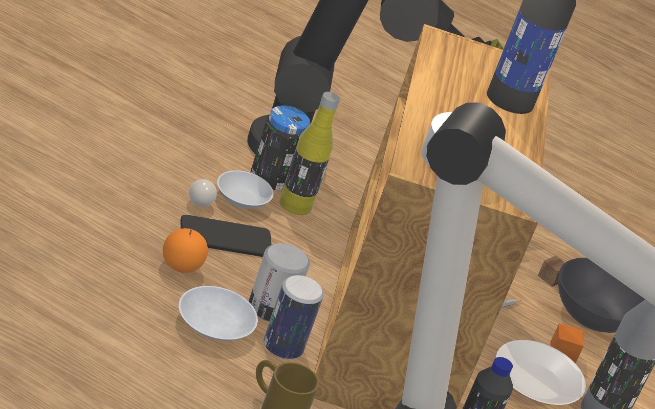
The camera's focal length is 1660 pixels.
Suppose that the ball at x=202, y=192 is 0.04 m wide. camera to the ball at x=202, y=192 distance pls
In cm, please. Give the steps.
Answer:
True size = 4.0 cm (your figure)
Edge pixels: (189, 193), (216, 193)
Apparent size = 216 - 189 = 27 px
Depth = focal length × true size / apparent size = 1660 × 4.0 / 27 = 245.9 cm
